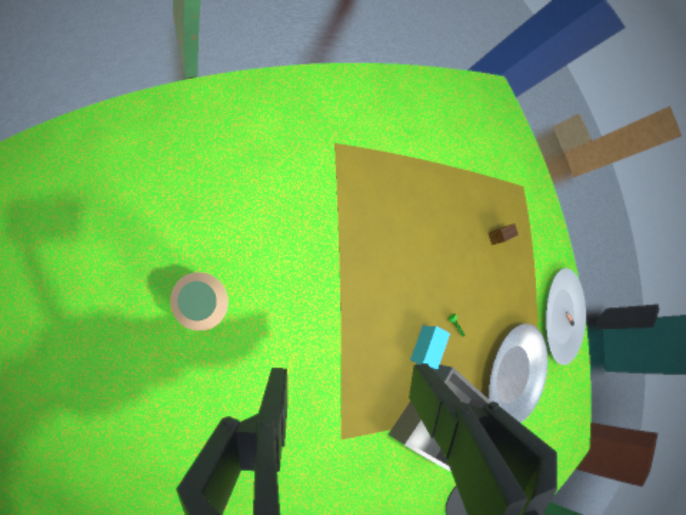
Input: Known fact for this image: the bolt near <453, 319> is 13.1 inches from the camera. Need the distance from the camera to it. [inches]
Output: 13.1
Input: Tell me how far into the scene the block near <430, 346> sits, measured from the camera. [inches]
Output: 11.8
